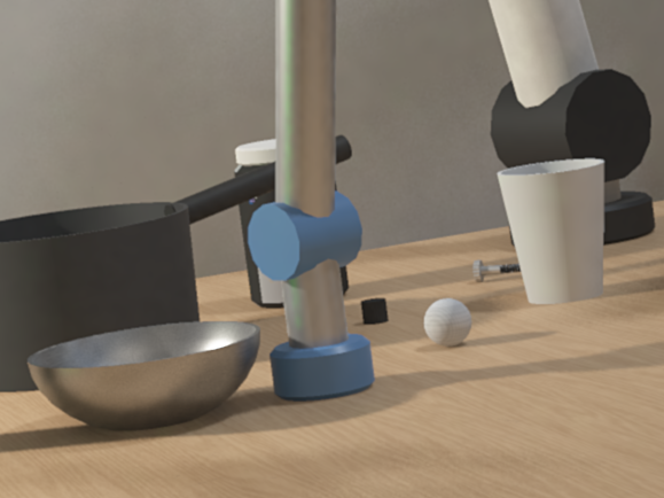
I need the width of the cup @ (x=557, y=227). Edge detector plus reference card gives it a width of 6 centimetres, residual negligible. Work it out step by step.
True span = 6.0 cm (given)
Answer: 6.0 cm
